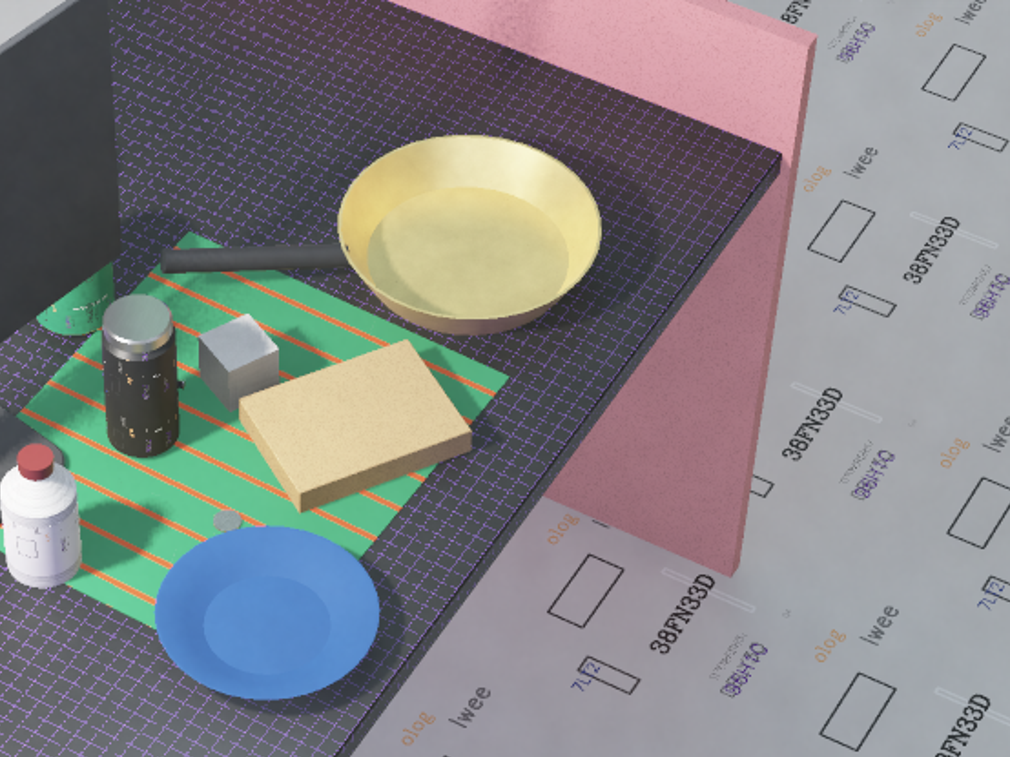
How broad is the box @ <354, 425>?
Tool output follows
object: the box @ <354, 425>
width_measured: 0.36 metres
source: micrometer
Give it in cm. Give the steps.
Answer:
Physical size ≈ 36.0 cm (given)
So the width is 36.0 cm.
